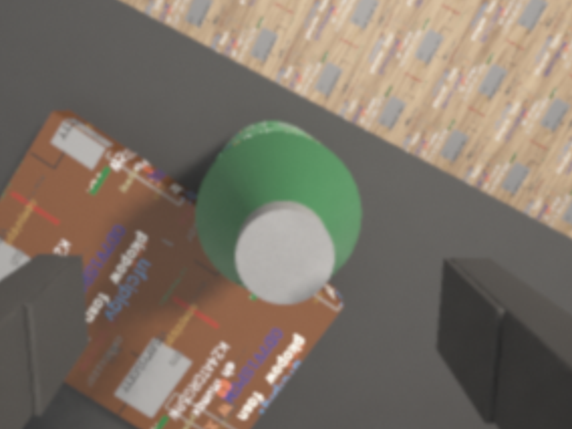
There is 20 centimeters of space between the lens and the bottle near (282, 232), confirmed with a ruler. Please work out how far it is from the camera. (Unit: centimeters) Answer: 20 cm
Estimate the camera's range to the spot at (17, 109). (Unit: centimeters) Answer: 40.6 cm
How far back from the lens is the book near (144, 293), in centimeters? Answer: 41.1 cm
